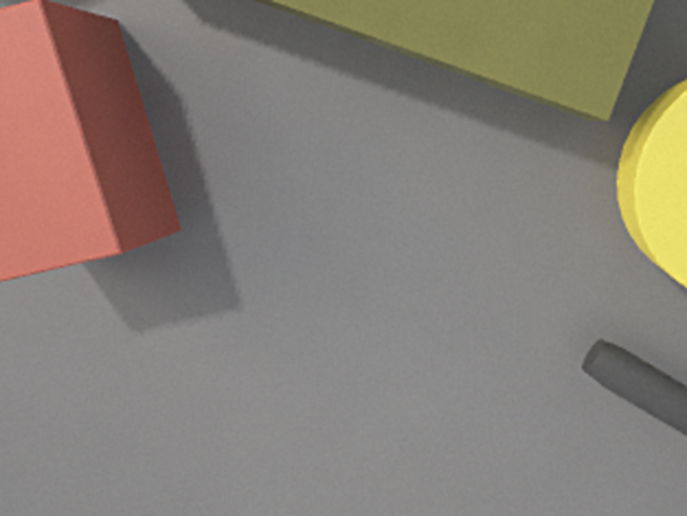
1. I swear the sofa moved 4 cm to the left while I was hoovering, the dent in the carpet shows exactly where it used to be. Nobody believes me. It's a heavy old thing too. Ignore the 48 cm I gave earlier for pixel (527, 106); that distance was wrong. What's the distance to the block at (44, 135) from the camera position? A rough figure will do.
It's about 18 cm away.
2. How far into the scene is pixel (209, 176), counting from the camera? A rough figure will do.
I'd say 21 cm.
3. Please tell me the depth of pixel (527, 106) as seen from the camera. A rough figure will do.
Approximately 20 cm.
